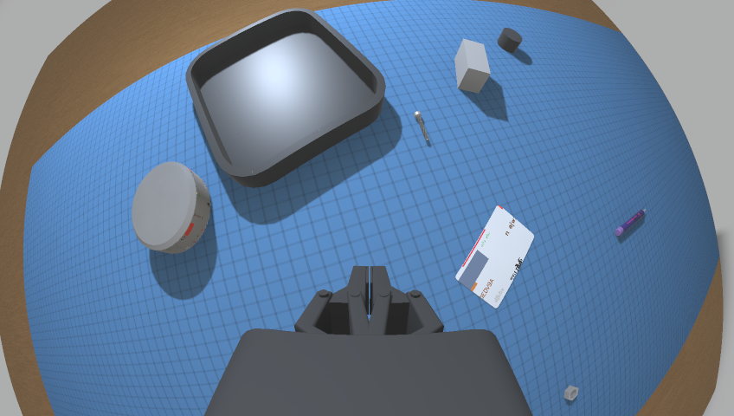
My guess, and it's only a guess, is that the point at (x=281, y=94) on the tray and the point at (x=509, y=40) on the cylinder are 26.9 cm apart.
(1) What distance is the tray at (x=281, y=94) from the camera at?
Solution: 25.7 cm
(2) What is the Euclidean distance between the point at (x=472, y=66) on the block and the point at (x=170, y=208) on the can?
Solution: 32.7 cm
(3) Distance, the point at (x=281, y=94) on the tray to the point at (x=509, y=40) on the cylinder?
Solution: 31.7 cm
